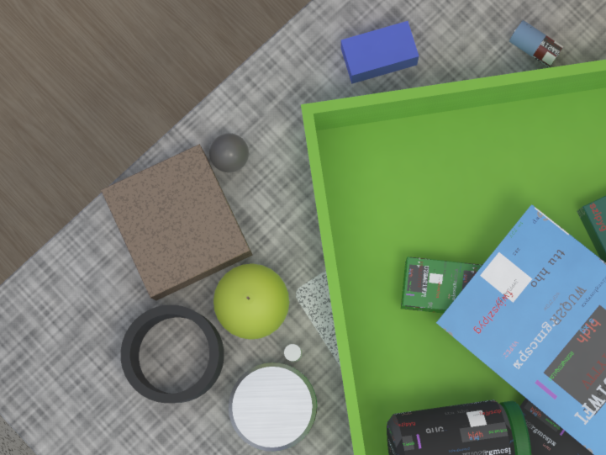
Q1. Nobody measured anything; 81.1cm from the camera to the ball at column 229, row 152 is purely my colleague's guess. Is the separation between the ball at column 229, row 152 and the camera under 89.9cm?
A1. No.

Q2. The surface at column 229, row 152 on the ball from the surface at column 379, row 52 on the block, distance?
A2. Roughly 18.3cm.

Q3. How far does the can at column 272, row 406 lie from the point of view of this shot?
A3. Roughly 109.2cm.

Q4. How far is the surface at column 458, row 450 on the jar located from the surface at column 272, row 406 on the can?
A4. Roughly 19.4cm.

